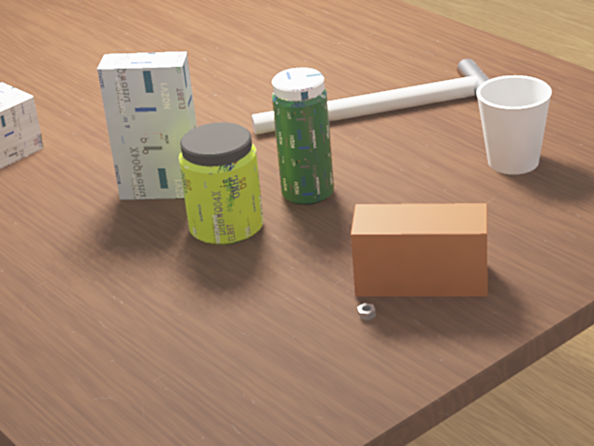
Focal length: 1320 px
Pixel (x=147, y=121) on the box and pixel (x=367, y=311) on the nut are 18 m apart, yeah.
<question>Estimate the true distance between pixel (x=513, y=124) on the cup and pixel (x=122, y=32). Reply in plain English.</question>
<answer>approx 0.73 m</answer>
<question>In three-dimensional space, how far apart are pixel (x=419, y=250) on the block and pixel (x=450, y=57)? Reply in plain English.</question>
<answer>I'd say 0.58 m.</answer>
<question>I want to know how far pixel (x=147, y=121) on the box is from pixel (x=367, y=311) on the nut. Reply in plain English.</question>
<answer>It looks closer to 0.37 m, so I'd double-check that 18 m.</answer>
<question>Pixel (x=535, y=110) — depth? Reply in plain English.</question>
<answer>Somewhere near 1.48 m.</answer>
